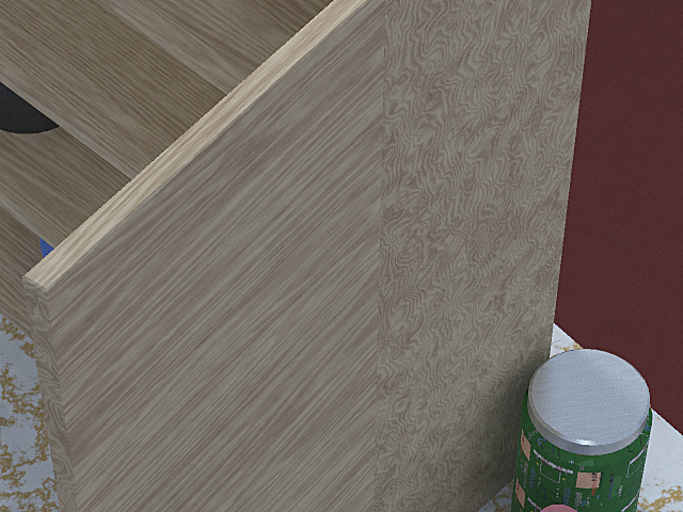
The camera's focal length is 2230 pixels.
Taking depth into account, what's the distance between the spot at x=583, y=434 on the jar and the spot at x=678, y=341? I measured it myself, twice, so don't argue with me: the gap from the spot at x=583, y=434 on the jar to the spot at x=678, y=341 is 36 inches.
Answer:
36 inches
